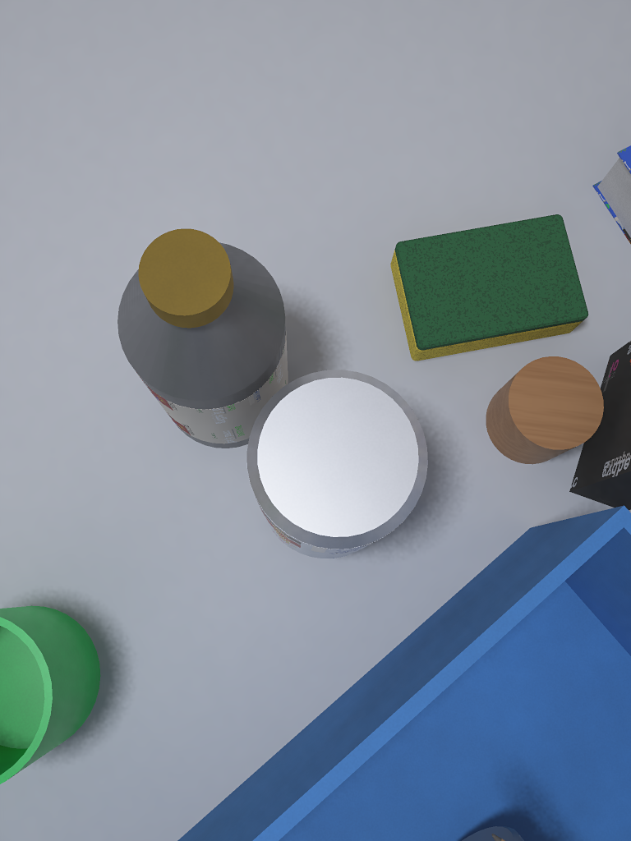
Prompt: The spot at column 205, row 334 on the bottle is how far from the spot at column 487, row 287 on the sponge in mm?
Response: approximately 179 millimetres

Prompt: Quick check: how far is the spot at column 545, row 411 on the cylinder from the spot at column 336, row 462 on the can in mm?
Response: approximately 131 millimetres

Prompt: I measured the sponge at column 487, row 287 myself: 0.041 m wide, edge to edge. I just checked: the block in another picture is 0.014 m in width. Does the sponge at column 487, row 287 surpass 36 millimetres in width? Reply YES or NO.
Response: YES

